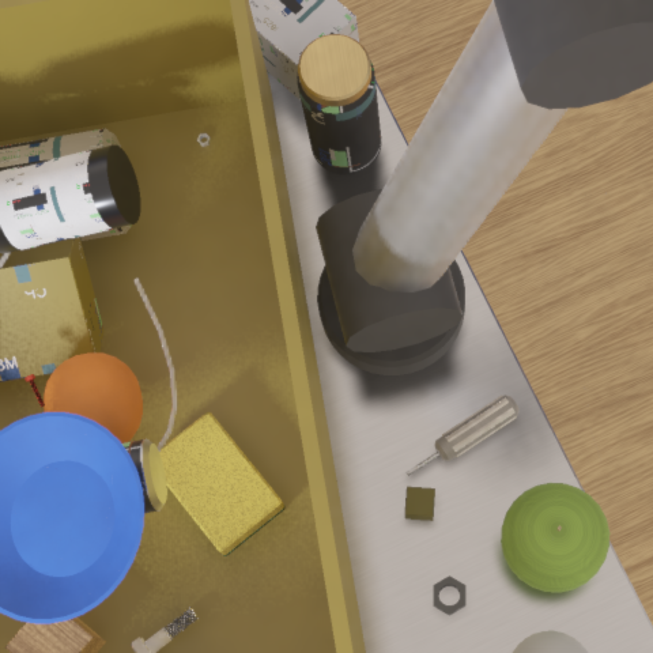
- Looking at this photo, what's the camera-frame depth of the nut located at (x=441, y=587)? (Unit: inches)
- 47 inches.
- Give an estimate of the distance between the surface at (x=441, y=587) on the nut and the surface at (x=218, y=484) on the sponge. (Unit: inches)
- 7.5 inches.
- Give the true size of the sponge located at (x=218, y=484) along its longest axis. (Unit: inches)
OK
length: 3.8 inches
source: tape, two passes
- 3.8 inches.
